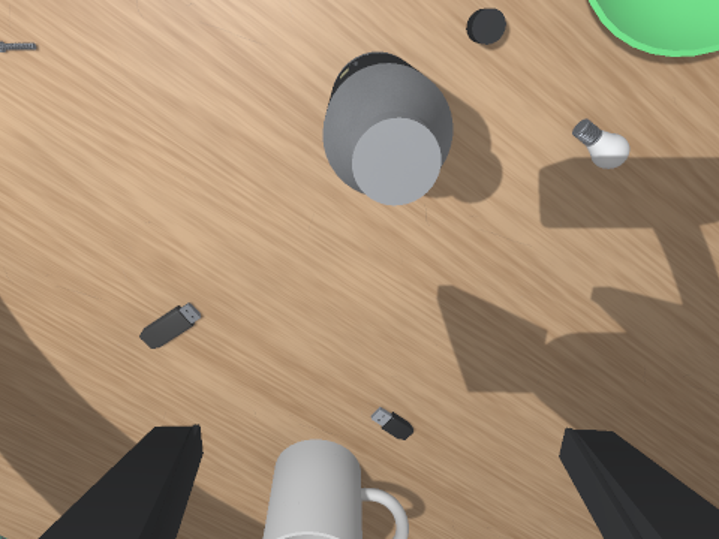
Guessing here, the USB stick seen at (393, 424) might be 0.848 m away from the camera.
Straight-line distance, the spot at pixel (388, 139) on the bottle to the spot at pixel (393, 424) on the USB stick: 0.295 m.
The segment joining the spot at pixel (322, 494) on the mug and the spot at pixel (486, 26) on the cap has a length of 0.329 m.
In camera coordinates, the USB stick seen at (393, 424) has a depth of 0.415 m.
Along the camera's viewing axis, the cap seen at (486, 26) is 0.284 m out.
